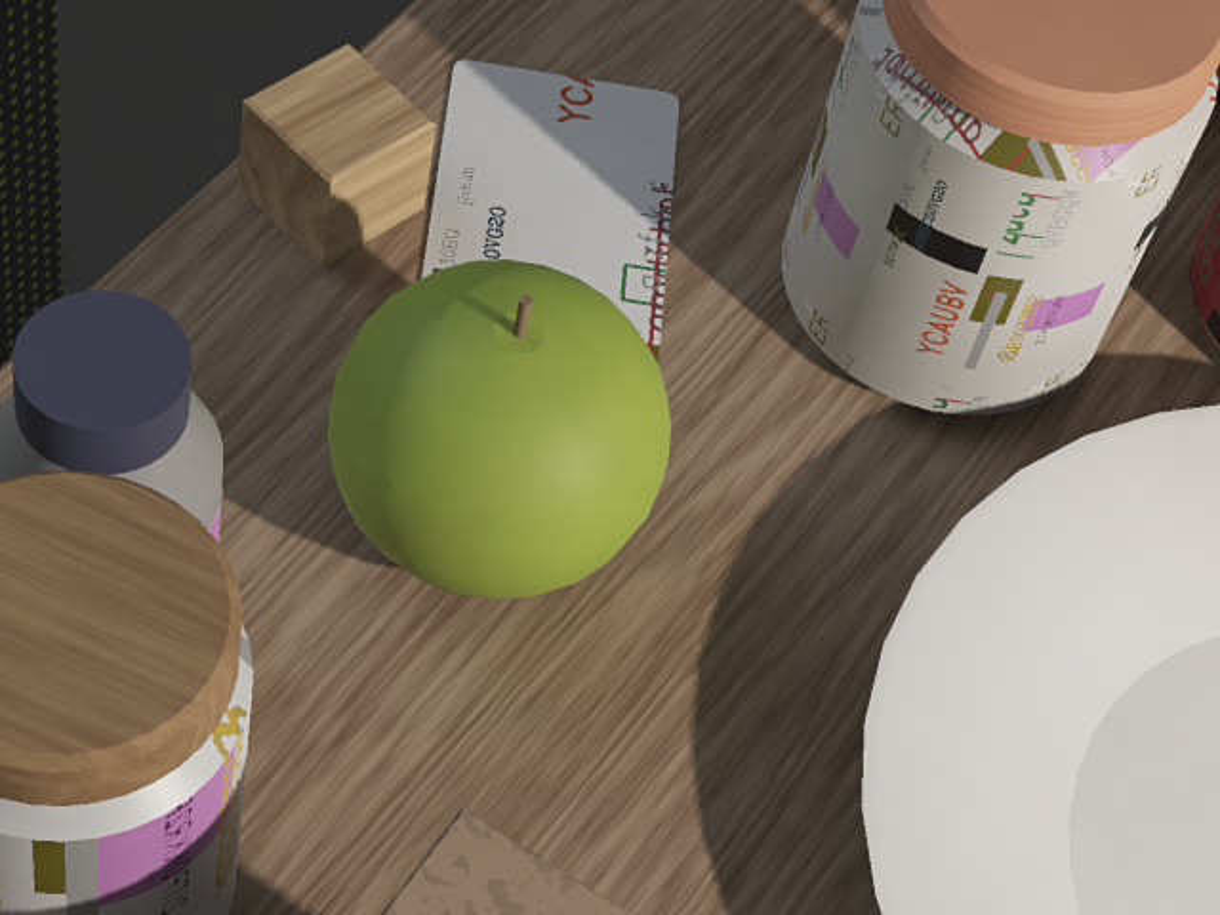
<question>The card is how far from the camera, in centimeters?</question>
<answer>61cm.</answer>
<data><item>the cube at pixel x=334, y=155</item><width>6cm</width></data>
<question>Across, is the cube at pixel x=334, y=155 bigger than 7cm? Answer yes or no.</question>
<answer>No.</answer>
